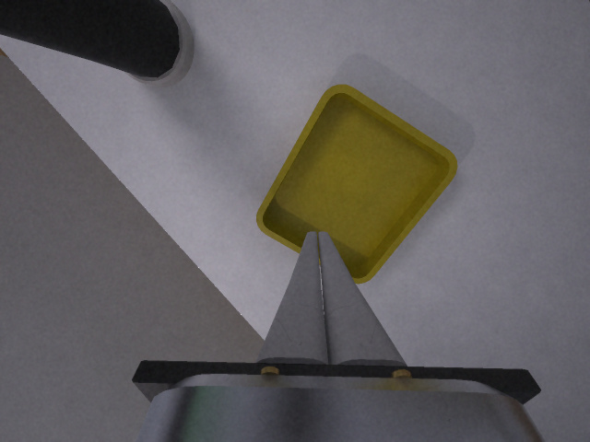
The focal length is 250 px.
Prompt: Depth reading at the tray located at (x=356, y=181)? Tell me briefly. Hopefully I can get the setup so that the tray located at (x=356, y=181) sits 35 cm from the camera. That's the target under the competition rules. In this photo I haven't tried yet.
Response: Measured from the camera, the tray located at (x=356, y=181) is 31.3 cm away.

